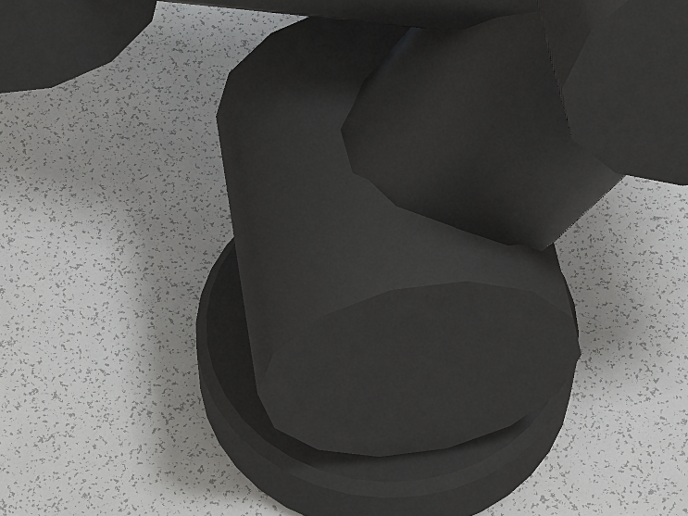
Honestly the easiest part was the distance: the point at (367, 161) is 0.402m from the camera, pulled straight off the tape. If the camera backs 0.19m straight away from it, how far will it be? 0.592m
